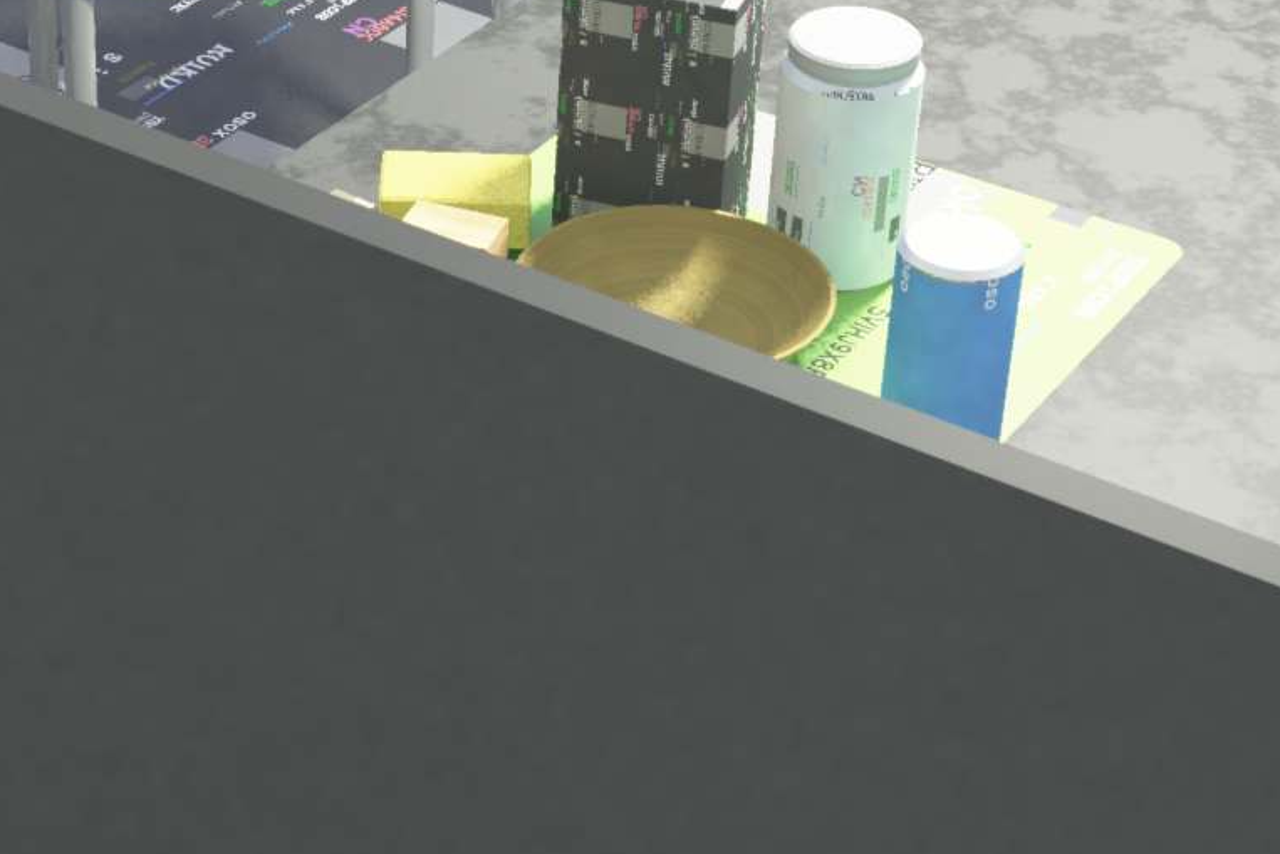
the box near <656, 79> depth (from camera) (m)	1.99
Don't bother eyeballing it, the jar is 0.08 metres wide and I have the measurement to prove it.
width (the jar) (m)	0.08
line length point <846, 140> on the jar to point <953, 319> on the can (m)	0.18
